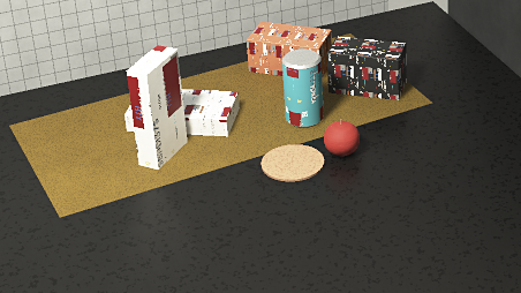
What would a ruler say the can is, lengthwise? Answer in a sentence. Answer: I make the can about 0.13 m.
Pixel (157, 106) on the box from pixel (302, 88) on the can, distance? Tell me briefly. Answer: Estimated: 0.25 m.
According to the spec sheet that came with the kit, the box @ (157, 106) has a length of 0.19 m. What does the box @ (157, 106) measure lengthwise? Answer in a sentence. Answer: No need to estimate: it's 0.19 m.
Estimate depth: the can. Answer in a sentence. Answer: The depth is 2.01 m.
